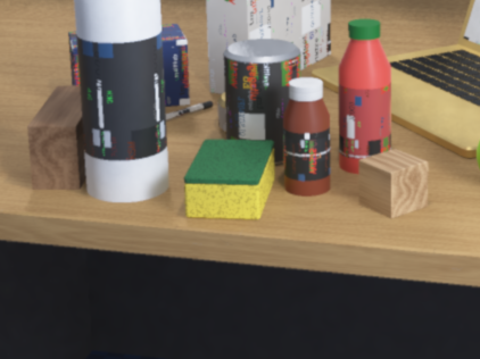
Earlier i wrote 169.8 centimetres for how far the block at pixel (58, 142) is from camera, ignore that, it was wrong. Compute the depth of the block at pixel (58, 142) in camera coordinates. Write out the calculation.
Real size ≈ 5.0 cm
Opposite edges: (28, 140), (82, 137)
Apparent size = √((82 - 28)² + (140 - 137)²) = 54 px
Focal length ≈ 1380 px
Distance from the camera = focal length × real size / apparent size = 1380 × 5.0 / 54 = 127.8 cm
